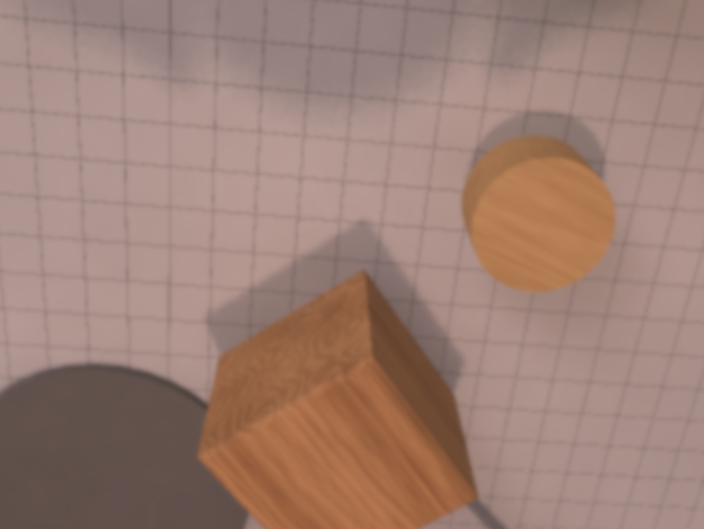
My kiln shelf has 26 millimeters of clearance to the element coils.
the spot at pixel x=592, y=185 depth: 233 millimeters
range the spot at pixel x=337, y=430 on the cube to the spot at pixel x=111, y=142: 100 millimeters
